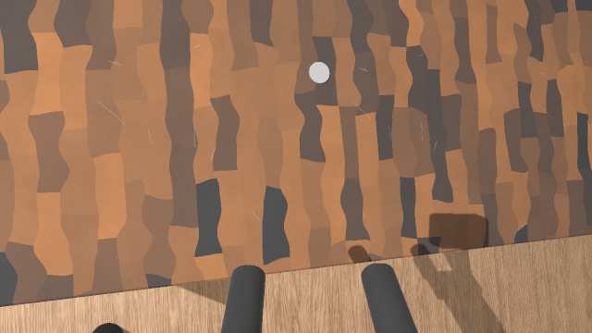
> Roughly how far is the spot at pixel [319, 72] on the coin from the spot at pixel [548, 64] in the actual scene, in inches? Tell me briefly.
I'd say 11.3 inches.
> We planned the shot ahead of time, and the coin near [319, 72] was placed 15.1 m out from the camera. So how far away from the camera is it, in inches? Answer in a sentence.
Roughly 15.1 inches. The 15.1 m figure must have the wrong number or unit.
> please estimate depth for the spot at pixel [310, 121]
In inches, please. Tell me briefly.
Estimated at 15 inches.
